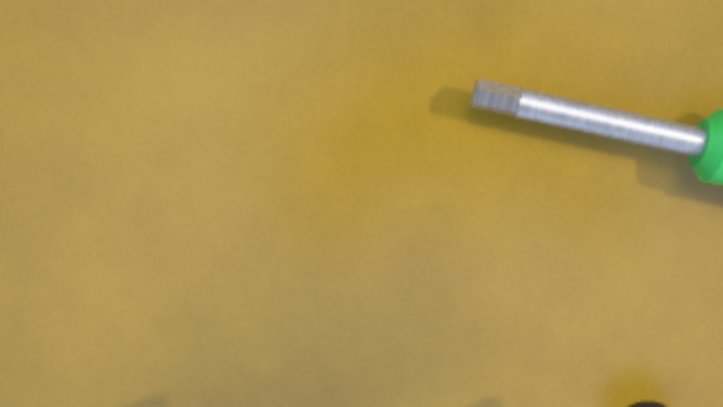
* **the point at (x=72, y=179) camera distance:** 21 centimeters
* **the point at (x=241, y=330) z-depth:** 22 centimeters
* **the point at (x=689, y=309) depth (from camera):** 22 centimeters
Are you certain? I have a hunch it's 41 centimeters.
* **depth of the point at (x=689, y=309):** 22 centimeters
